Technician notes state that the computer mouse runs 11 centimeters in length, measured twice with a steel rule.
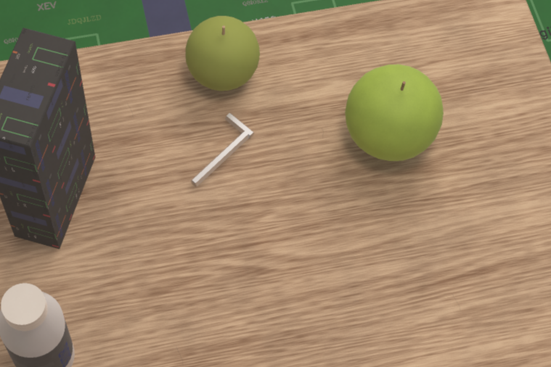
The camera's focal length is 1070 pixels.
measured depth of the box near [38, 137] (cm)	71.7
